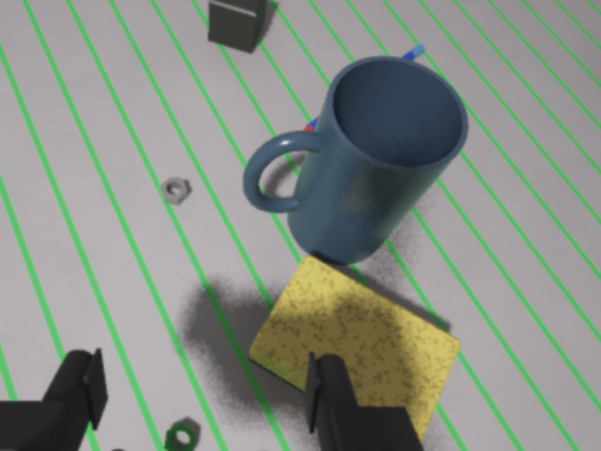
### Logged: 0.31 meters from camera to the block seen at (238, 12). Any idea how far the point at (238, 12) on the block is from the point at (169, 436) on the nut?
0.258 meters

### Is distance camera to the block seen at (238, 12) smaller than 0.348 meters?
yep

